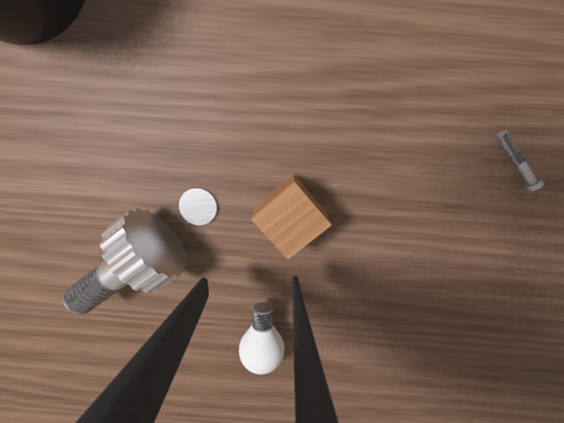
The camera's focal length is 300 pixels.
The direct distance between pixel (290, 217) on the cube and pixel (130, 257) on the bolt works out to 8.5 centimetres.
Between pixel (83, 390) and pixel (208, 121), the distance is 23.2 centimetres.
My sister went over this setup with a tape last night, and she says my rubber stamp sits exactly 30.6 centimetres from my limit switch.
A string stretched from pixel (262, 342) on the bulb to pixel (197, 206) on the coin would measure 9.6 centimetres.
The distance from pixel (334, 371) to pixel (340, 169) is 15.2 centimetres.
